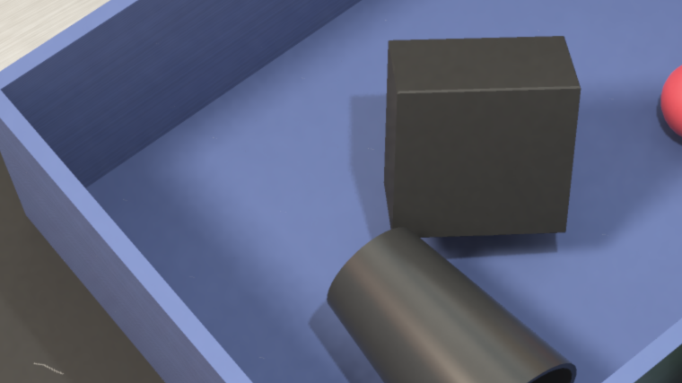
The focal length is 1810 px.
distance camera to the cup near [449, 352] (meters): 0.8
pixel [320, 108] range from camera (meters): 0.96
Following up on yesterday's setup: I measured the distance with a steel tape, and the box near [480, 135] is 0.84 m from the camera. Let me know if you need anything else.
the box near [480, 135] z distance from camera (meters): 0.84
